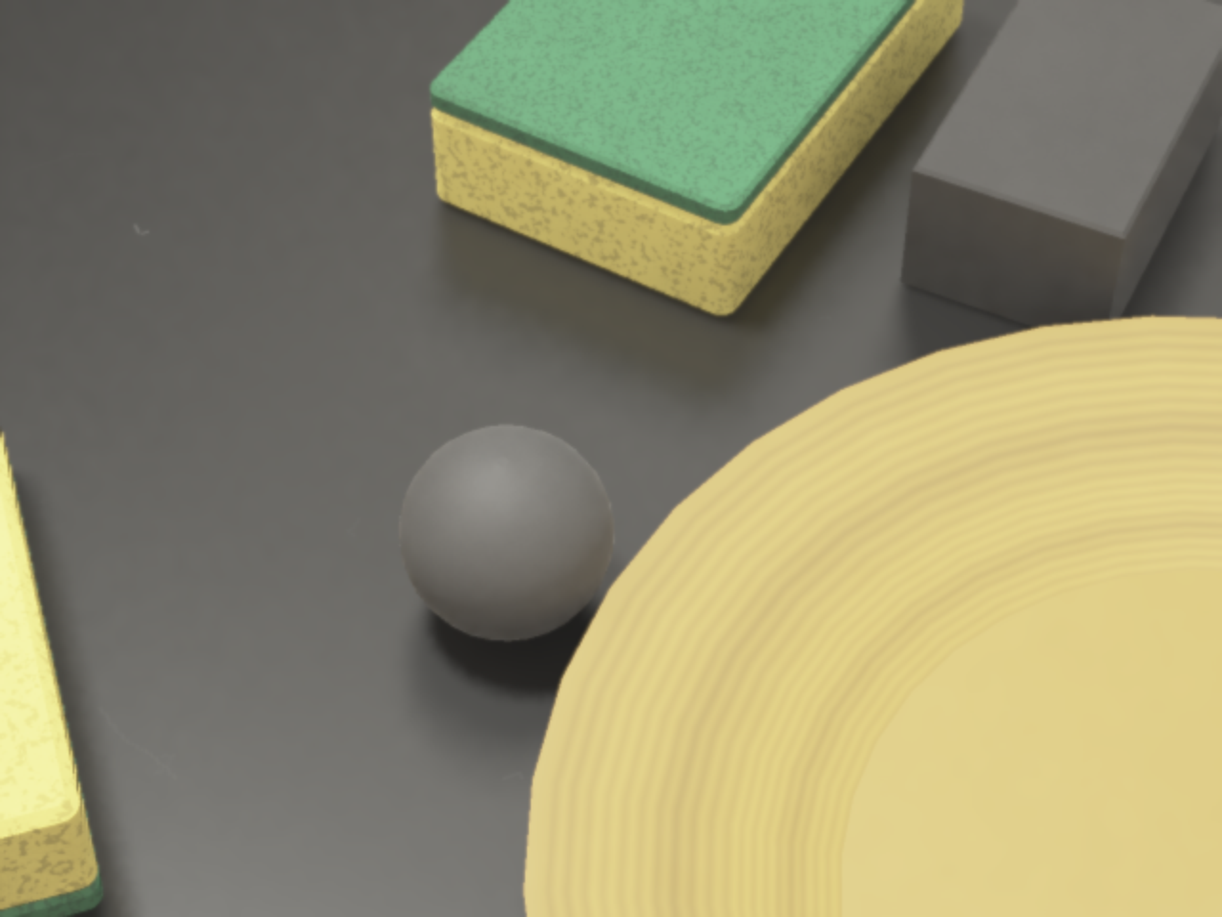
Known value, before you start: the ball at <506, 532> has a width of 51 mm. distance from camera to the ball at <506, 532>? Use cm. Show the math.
True size = 5.1 cm (your figure)
Opposite edges: (400, 532), (613, 532)
Size in pixels = 613 − 400 = 213 px
Focal length ≈ 2660 px
Depth = focal length × true size / size in pixels = 2660 × 5.1 / 213 = 63.7 cm
